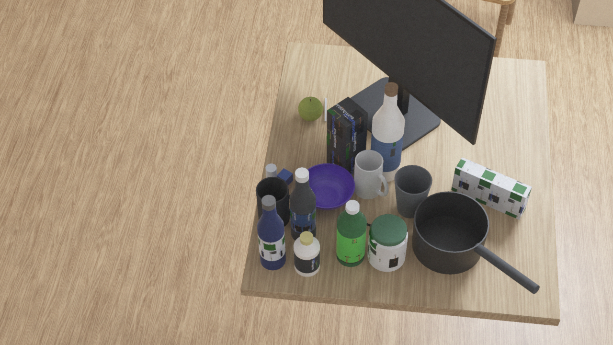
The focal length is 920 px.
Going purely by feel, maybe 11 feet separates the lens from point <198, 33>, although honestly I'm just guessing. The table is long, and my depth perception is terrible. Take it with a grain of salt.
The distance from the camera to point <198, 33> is 13 feet.
